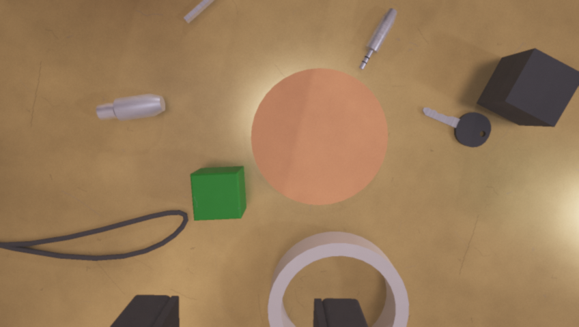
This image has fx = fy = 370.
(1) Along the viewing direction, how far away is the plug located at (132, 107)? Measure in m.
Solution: 0.236
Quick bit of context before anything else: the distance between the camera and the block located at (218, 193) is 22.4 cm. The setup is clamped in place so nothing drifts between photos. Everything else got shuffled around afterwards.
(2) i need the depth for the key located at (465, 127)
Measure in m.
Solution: 0.244
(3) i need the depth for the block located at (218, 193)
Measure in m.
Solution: 0.224
